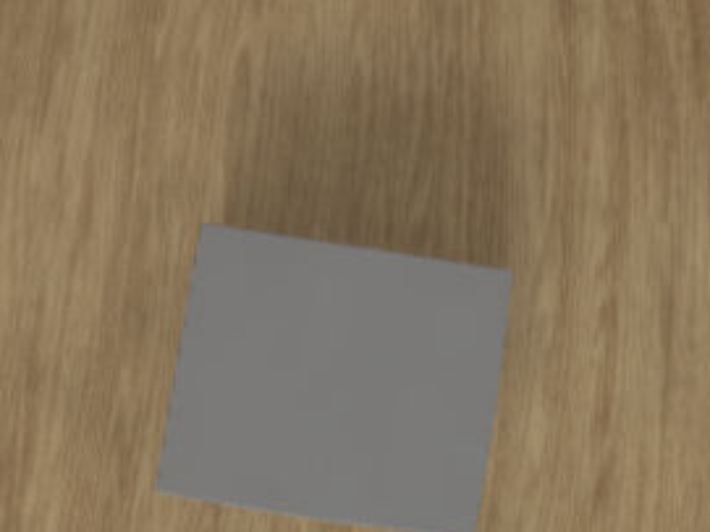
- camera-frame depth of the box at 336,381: 386 mm
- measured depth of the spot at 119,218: 459 mm
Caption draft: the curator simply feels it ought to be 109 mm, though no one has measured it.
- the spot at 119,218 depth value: 459 mm
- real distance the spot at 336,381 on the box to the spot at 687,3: 352 mm
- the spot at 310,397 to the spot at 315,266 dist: 62 mm
